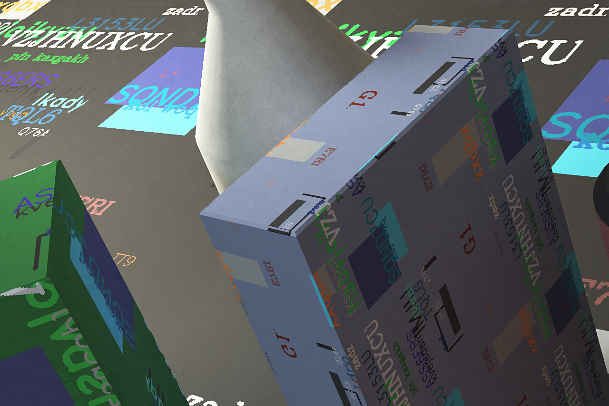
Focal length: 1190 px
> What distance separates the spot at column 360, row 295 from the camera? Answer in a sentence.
Seen from the camera, the spot at column 360, row 295 lies at a depth of 299mm.
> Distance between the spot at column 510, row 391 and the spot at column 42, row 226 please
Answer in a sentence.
Going straight from the spot at column 510, row 391 to the spot at column 42, row 226 covers 146mm.
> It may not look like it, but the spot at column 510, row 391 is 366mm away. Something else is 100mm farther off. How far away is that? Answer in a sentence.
Going by the figure you gave, it's 466mm.
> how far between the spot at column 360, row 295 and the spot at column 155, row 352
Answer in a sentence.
The direct distance between the spot at column 360, row 295 and the spot at column 155, row 352 works out to 113mm.
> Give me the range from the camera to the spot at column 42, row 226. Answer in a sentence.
The distance between the lens and the spot at column 42, row 226 is 332mm.
